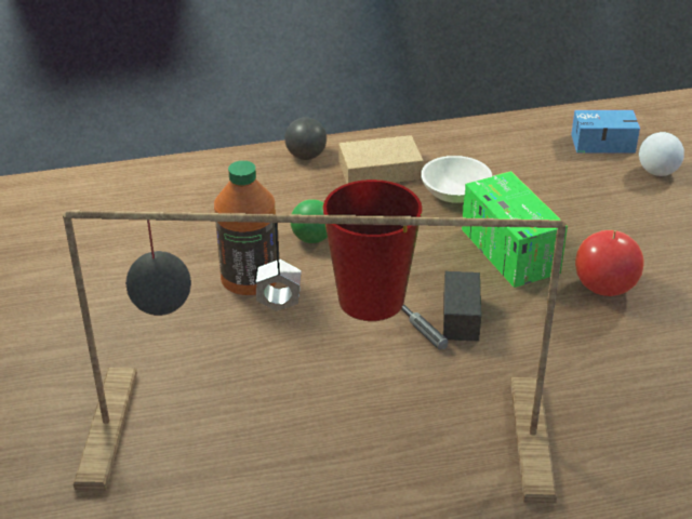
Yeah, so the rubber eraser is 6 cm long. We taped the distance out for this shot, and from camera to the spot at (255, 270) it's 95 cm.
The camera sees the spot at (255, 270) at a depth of 95 cm.
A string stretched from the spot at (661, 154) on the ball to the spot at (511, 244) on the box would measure 22 cm.
